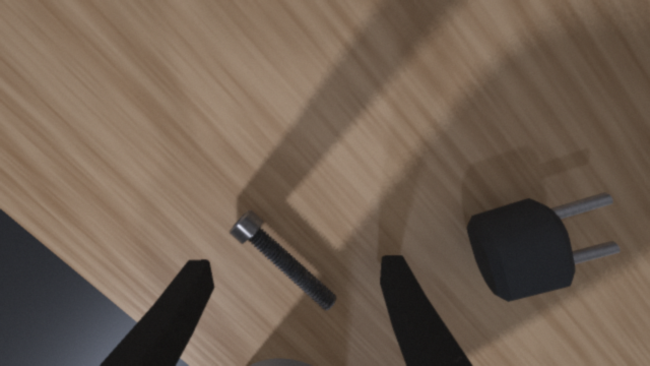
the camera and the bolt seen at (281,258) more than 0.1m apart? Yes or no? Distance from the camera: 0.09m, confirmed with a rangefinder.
no
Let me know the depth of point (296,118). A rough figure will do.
Depth: 0.08m.
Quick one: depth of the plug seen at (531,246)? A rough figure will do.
That's 0.07m.
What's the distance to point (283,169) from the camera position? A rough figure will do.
It's 0.09m away.
